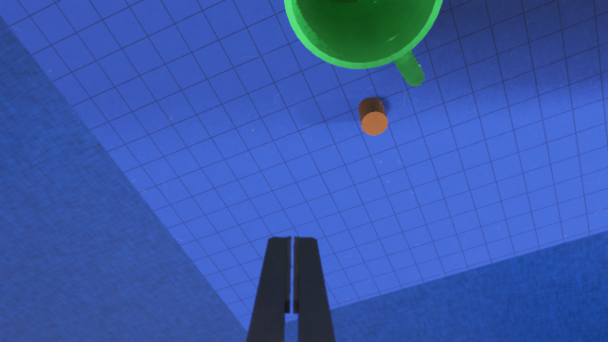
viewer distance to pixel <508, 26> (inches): 12.6
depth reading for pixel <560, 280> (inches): 65.4
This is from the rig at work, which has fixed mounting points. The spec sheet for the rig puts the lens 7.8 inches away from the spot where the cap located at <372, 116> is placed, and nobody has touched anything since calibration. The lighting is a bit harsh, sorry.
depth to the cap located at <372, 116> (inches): 7.8
